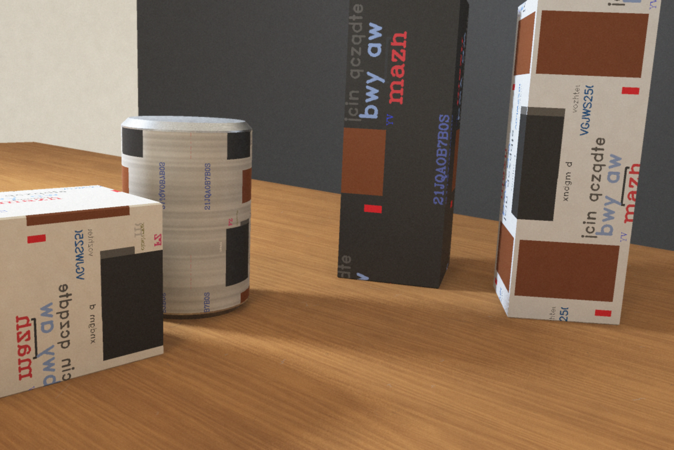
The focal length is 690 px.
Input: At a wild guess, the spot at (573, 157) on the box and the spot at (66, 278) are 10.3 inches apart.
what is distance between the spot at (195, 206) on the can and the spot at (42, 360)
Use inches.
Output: 4.5 inches.
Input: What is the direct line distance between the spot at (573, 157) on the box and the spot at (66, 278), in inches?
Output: 10.9 inches.
